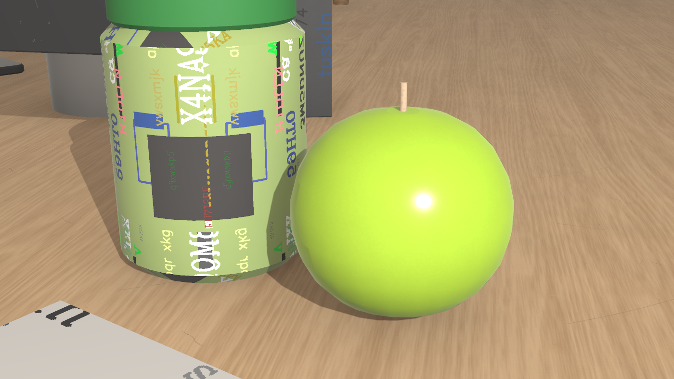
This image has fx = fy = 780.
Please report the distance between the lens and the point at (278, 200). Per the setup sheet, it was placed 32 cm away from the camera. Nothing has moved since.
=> 32 cm from the camera.
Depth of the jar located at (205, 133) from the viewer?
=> That's 29.7 cm.
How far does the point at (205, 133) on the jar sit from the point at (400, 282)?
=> I get 9.5 cm.
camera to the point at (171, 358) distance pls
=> Depth: 19.2 cm.
